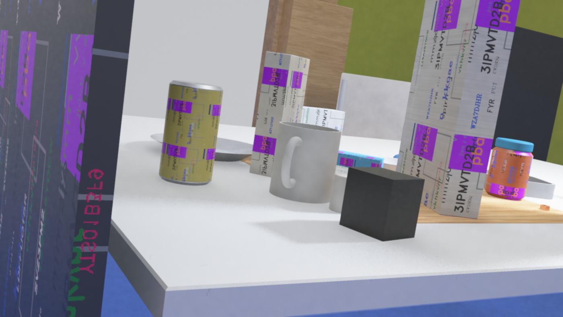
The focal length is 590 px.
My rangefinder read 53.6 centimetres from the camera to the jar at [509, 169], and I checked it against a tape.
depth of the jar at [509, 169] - 53.6 centimetres
